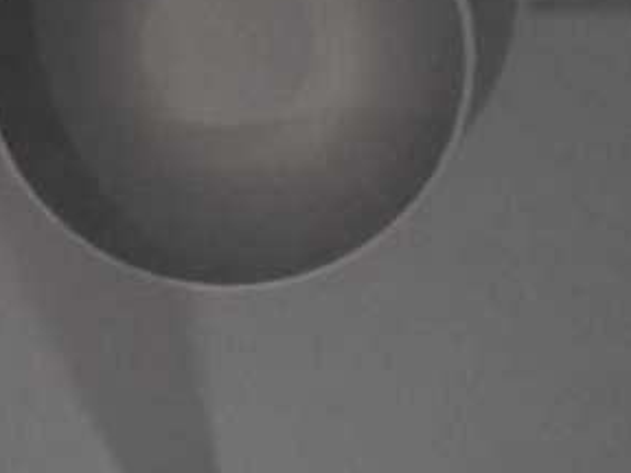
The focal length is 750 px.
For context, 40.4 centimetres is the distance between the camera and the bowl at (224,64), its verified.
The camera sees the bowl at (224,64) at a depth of 40.4 centimetres.
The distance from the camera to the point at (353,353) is 53.7 centimetres.
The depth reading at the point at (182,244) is 42.1 centimetres.
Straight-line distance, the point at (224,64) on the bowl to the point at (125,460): 34.5 centimetres.
